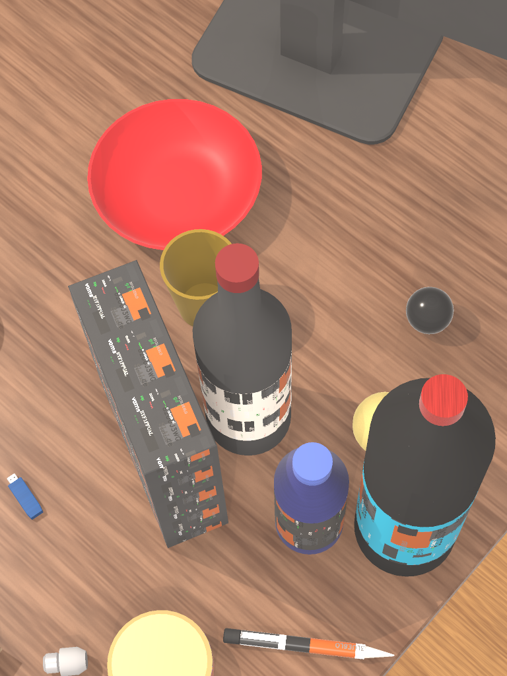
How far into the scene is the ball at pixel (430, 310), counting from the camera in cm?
118
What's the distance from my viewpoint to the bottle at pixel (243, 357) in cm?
99
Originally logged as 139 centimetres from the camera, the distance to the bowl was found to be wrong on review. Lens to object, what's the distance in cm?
128
